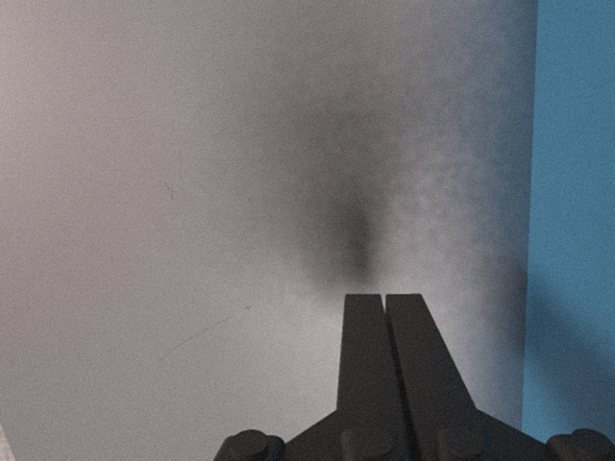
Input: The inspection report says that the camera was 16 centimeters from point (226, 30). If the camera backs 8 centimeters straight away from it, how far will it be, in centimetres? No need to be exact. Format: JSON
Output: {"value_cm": 24}
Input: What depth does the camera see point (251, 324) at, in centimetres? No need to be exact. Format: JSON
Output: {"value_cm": 19}
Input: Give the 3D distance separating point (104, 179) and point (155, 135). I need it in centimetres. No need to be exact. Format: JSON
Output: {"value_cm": 2}
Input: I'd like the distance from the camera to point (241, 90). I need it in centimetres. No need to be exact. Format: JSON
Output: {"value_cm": 17}
